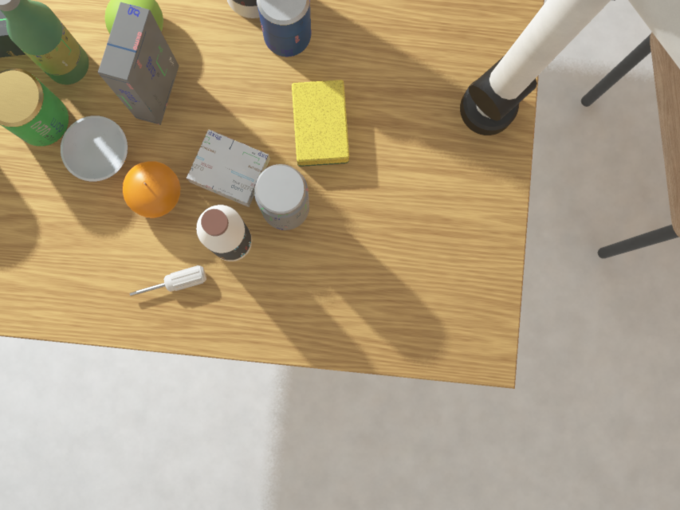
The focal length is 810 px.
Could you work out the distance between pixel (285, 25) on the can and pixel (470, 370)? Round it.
50 centimeters
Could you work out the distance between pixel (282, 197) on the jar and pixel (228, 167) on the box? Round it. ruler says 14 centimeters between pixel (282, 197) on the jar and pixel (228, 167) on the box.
14 centimeters
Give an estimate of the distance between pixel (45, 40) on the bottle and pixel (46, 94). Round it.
7 centimeters
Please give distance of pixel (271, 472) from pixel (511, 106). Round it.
119 centimeters
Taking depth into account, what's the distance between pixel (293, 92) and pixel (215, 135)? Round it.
12 centimeters
